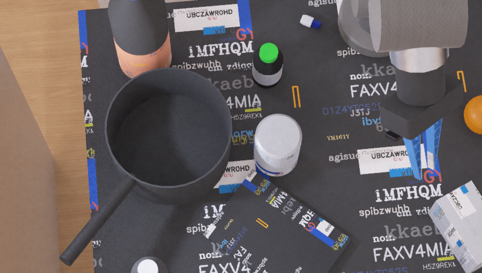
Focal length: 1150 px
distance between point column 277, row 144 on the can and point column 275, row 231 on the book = 0.5 feet
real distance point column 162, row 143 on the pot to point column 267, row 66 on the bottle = 0.7 feet
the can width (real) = 0.2 feet
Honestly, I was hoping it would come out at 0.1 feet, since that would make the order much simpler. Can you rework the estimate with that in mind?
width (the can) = 0.2 feet
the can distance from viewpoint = 5.9 feet
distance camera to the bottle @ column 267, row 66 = 6.1 feet
